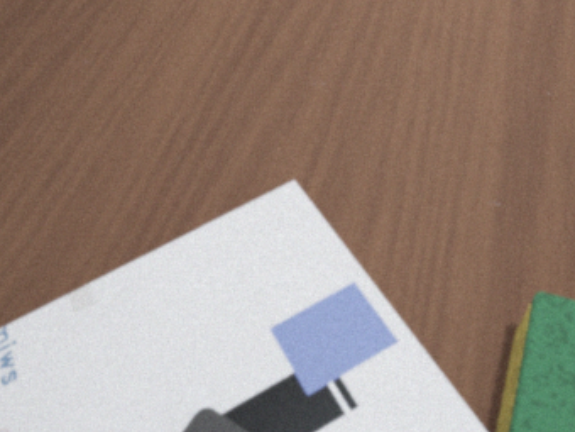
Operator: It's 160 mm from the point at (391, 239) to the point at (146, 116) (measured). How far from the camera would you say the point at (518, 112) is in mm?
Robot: 270
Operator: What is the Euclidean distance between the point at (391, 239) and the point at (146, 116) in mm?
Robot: 160
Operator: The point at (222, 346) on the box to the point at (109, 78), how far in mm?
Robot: 220
